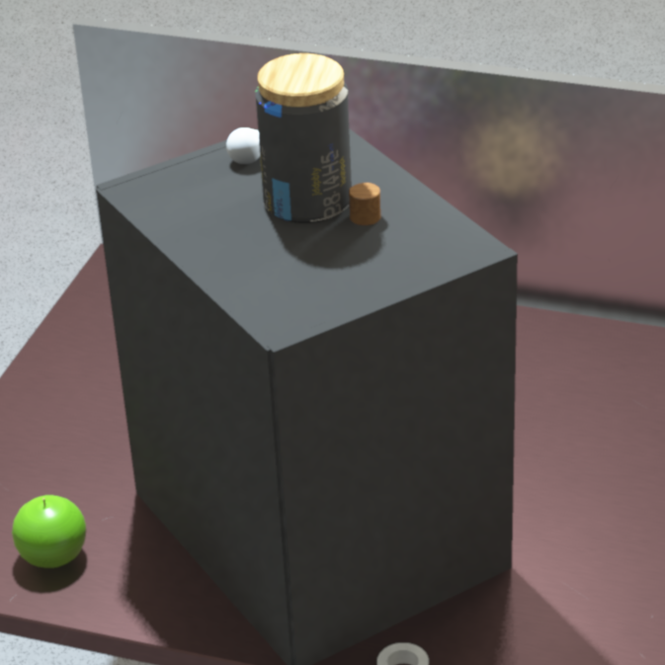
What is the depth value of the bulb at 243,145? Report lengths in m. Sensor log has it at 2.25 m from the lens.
2.25 m.
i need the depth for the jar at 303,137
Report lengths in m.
2.1 m.
